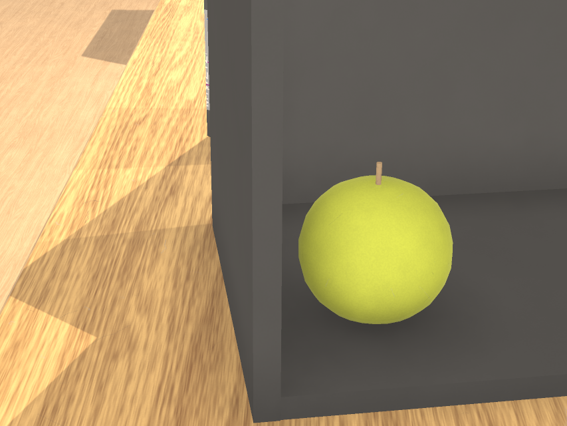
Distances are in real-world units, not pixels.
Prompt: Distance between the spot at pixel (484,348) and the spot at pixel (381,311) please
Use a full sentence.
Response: As the crow flies, the spot at pixel (484,348) to the spot at pixel (381,311) is 0.05 m.

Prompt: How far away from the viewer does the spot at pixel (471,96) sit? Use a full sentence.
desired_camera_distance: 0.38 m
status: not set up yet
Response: Along the camera's viewing axis, the spot at pixel (471,96) is 0.593 m out.

